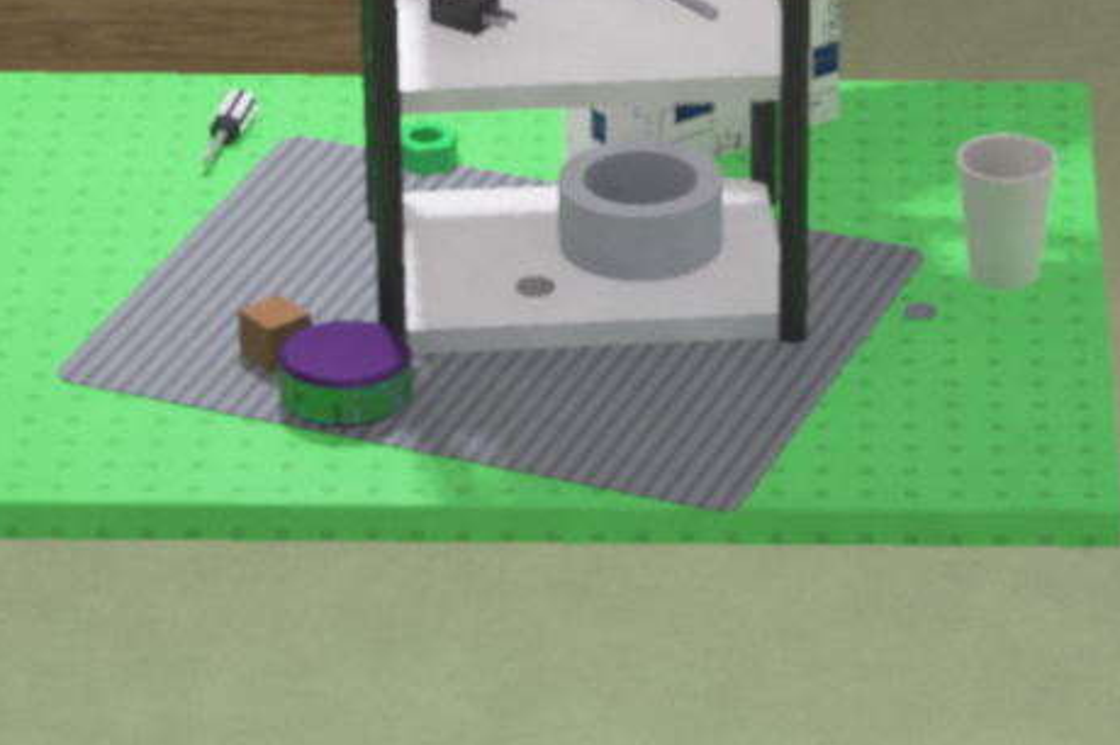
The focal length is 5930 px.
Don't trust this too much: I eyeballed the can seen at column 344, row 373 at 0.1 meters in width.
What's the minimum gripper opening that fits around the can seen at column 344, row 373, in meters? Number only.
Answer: 0.08
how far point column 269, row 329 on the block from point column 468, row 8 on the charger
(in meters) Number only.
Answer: 0.24
